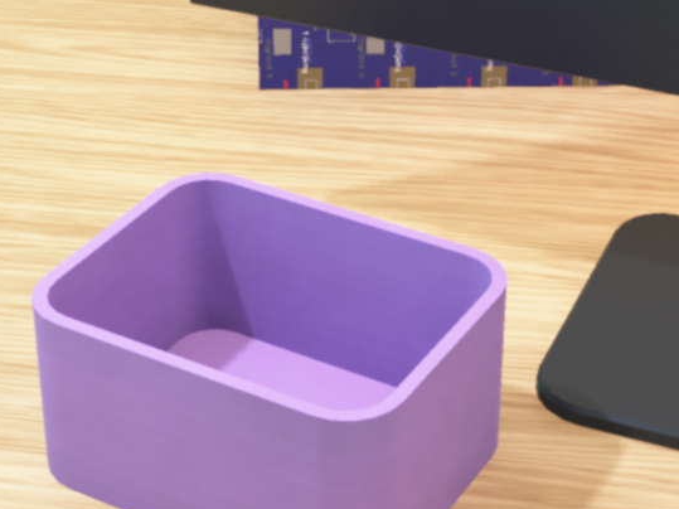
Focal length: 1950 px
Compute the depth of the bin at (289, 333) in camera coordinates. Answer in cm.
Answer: 85.4
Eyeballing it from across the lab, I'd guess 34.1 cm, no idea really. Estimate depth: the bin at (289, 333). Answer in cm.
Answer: 85.4
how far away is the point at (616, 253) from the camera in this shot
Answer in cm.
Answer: 91.3
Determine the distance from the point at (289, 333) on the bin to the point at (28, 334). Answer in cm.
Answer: 11.9
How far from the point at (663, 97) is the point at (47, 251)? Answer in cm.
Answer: 35.4
